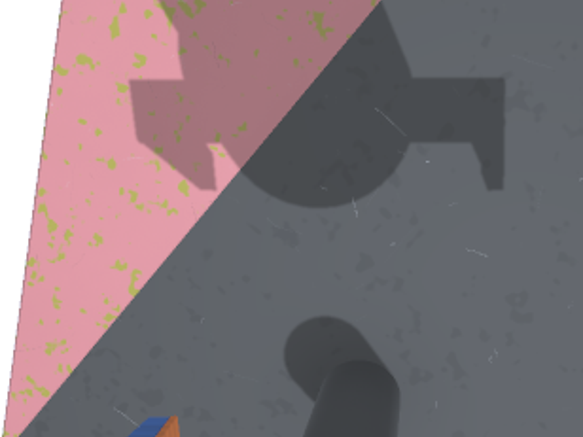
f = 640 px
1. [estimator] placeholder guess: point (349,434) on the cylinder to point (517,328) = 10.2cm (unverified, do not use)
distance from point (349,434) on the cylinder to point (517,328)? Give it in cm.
9.4cm.
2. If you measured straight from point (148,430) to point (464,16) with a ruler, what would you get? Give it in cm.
18.6cm.
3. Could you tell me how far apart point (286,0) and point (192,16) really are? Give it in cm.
3.6cm.
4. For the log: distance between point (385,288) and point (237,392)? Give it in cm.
8.2cm.
